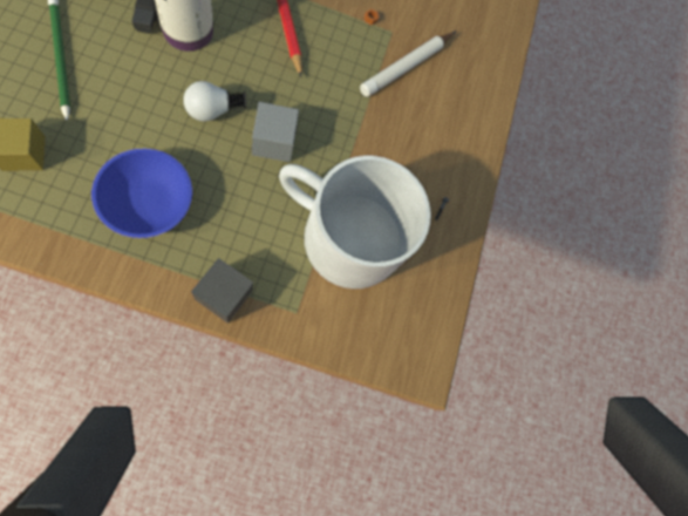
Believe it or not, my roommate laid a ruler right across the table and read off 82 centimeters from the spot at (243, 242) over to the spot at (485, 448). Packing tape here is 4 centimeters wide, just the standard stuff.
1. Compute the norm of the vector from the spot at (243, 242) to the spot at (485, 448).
82 centimeters
